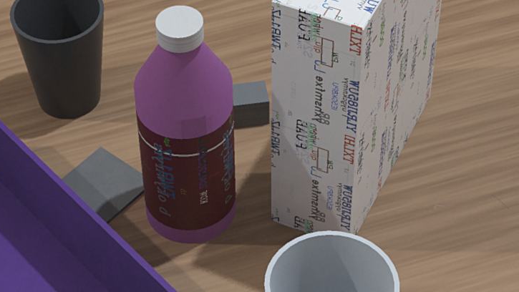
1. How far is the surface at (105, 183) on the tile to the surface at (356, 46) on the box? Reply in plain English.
About 10.4 inches, straight-line.
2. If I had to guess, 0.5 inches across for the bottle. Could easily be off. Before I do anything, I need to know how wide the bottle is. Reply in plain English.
2.5 inches
